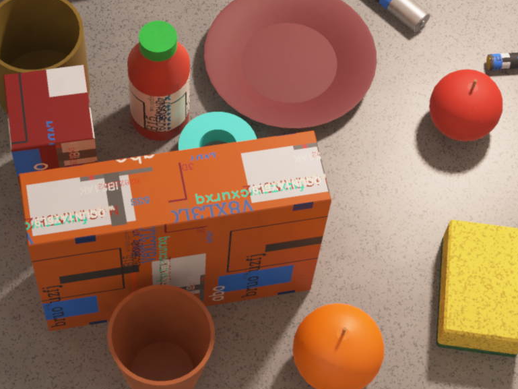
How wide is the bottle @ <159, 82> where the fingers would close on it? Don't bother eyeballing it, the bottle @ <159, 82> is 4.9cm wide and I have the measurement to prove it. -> 4.9cm
